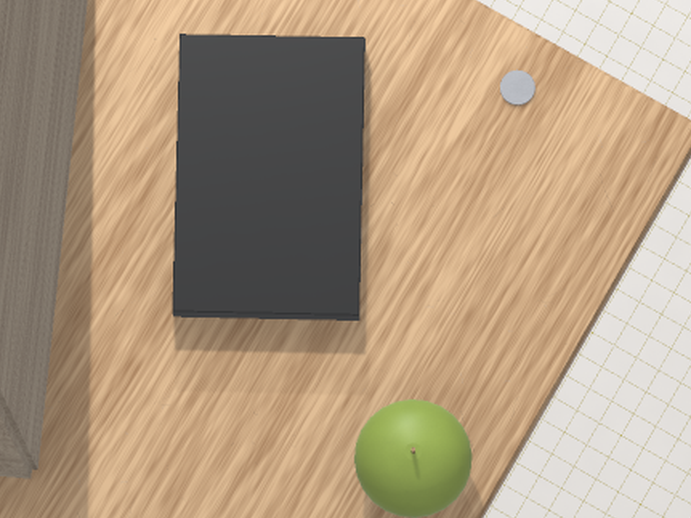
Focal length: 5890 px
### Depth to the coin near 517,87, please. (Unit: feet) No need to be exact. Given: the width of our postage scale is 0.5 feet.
12 feet

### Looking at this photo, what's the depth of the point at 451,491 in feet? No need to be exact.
11 feet

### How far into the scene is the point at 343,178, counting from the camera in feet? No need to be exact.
11 feet

